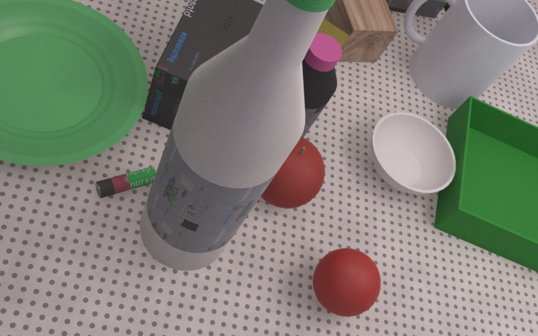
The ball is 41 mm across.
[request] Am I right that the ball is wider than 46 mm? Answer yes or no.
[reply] no
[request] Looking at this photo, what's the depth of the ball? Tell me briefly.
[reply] Depth: 363 mm.
